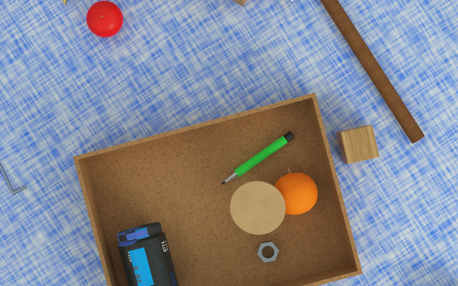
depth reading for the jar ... 1.37 meters
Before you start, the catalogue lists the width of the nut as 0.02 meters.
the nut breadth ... 0.02 meters
